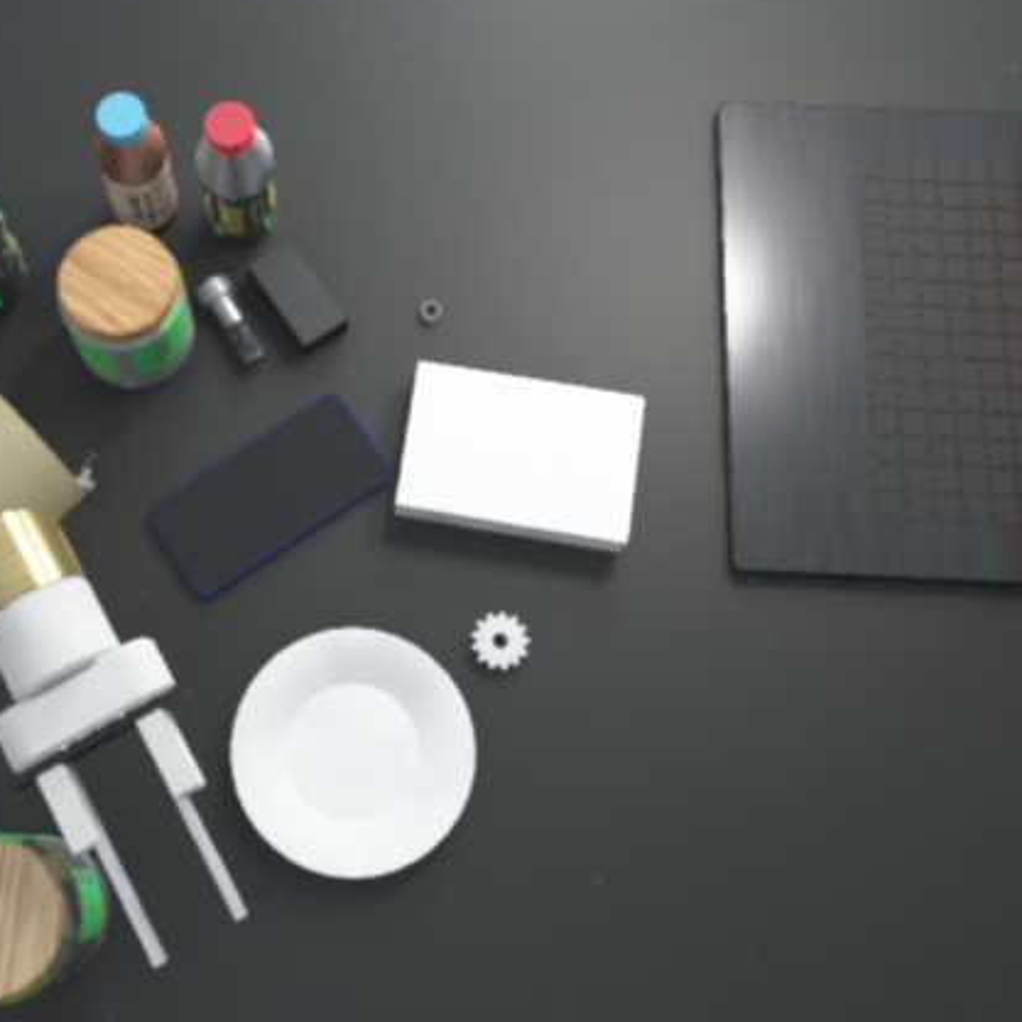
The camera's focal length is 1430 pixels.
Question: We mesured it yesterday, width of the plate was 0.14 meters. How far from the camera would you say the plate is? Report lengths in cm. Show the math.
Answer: Physical size = 14.0 cm, as given
Edges: (267, 666), (440, 839)
Size in the image = sqrt((440 - 267)**2 + (839 - 666)**2) = 245 px
Distance = focal length * physical size / size in the image = 1430 * 14.0 / 245 = 81.7 cm
